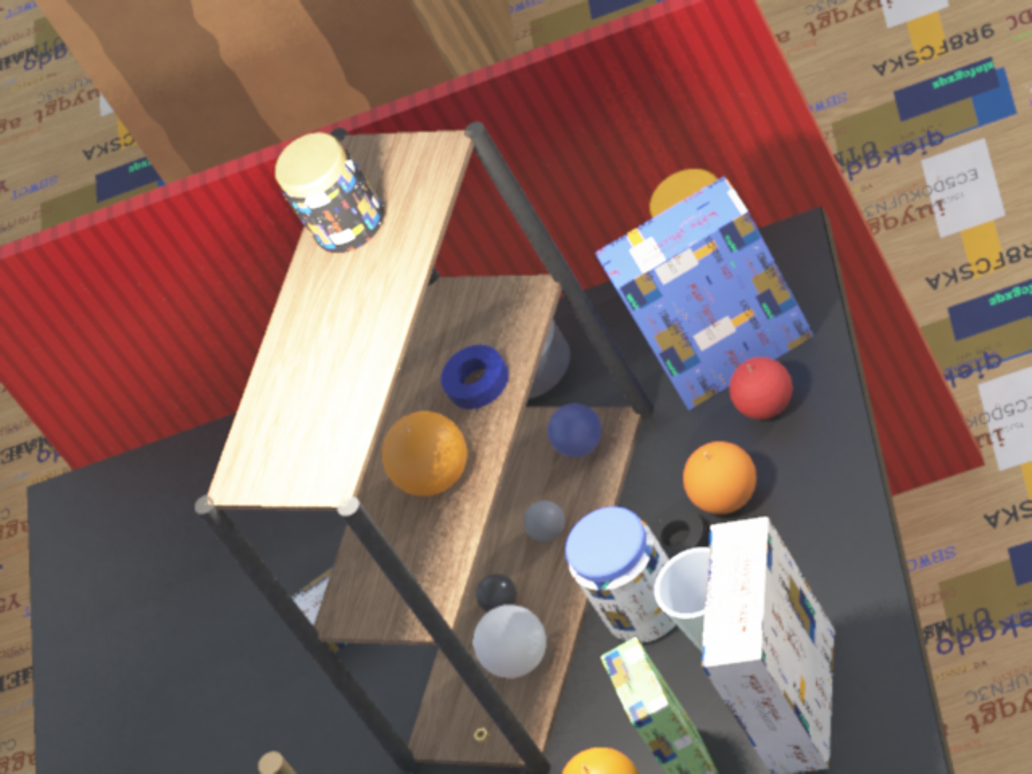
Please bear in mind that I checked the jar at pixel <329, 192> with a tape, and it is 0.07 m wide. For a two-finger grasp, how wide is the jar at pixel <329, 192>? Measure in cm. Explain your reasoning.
Physical span ≈ 7.0 cm (as stated)
Answer: 7.0 cm
